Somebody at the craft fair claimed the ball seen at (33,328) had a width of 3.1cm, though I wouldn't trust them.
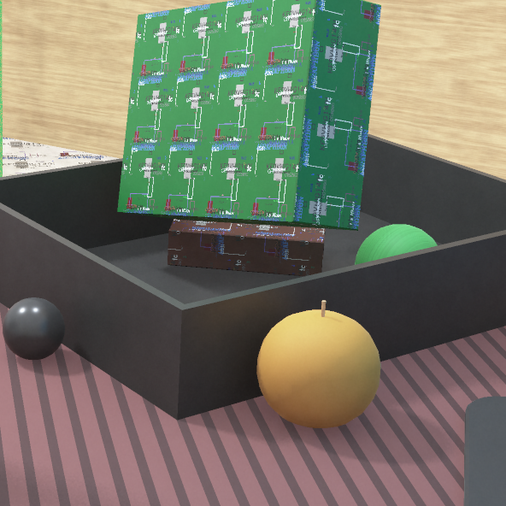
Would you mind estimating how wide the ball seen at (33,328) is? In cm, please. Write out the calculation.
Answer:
Distance from the camera ≈ 94.1 cm
Edges: (2, 328), (64, 328)
Span in the image = 64 - 2 = 62 px
Focal length ≈ 1390 px
Actual span = distance from the camera * span in the image / focal length = 94.1 * 62 / 1390 = 4.2 cm
